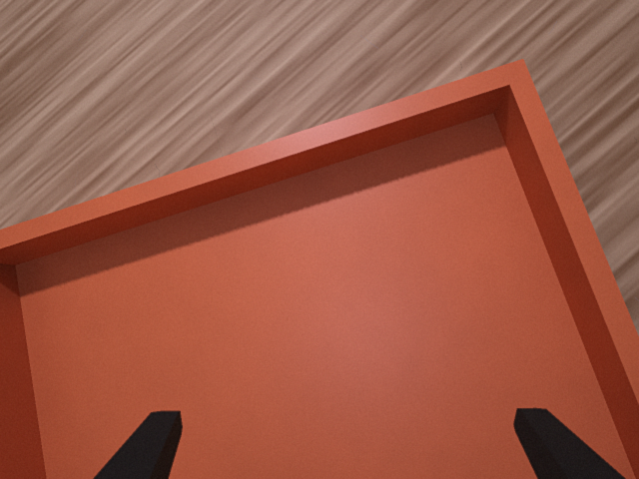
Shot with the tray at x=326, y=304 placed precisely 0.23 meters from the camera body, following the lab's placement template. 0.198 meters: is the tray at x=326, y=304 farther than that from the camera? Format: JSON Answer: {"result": true}
